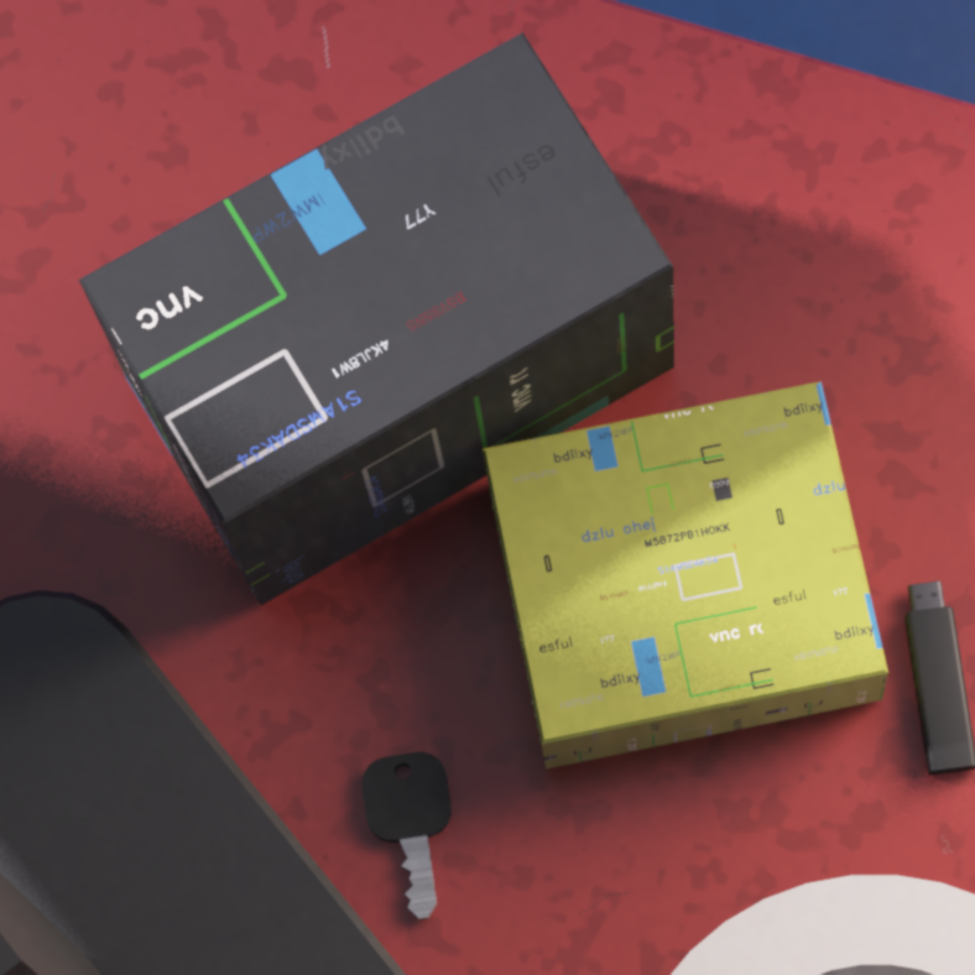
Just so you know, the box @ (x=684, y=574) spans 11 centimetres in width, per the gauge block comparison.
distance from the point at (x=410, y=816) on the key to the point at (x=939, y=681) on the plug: 17.5 centimetres
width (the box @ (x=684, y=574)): 11 centimetres
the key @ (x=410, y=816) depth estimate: 115.3 centimetres
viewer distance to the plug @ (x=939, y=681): 116.3 centimetres
